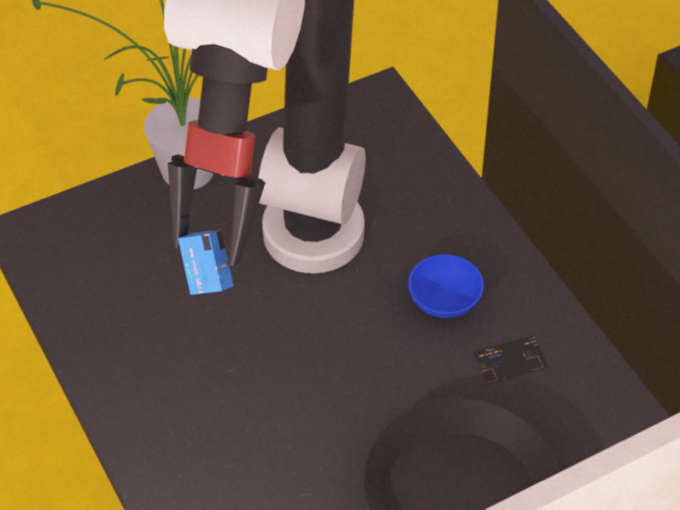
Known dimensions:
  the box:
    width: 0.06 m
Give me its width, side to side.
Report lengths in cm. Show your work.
Actual size = 6.0 cm (as stated)
So the width is 6.0 cm.
